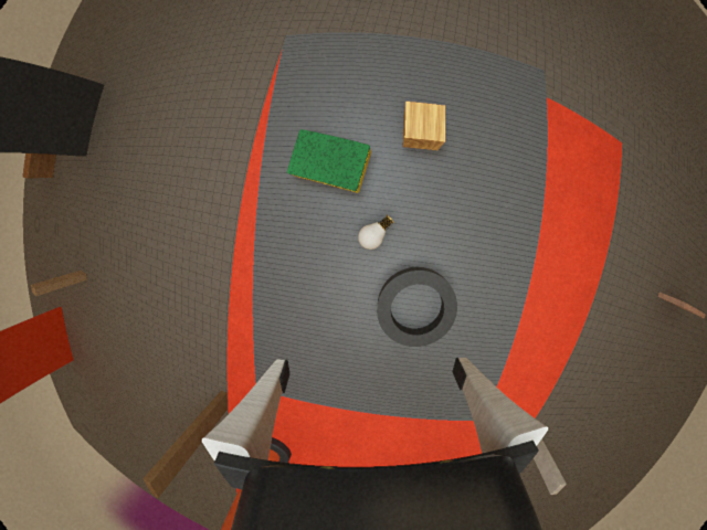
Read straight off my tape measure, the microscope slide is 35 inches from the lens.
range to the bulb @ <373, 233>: 14 inches
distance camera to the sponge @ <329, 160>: 13 inches
